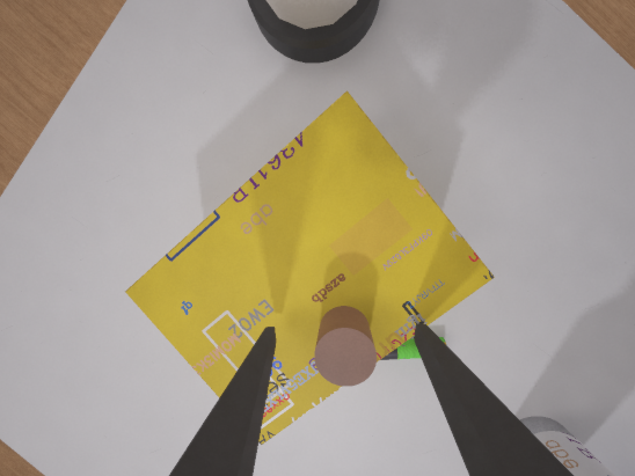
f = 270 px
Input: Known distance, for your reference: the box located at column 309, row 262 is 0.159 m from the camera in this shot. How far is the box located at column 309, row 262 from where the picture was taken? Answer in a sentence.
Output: Seen from the camera, the box located at column 309, row 262 lies at a depth of 0.159 m.
